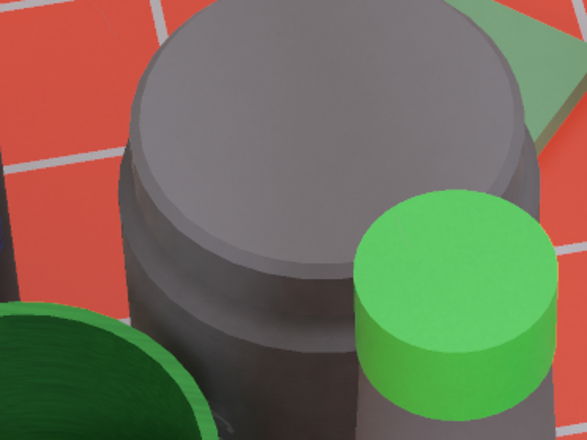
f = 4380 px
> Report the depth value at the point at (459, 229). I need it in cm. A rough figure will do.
65 centimetres
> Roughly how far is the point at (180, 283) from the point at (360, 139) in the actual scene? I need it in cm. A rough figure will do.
4 centimetres
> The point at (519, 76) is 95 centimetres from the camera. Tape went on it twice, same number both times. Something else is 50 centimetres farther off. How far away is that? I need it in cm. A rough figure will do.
145 centimetres
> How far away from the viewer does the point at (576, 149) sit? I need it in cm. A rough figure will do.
95 centimetres
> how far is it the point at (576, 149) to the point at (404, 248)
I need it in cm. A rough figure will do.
31 centimetres
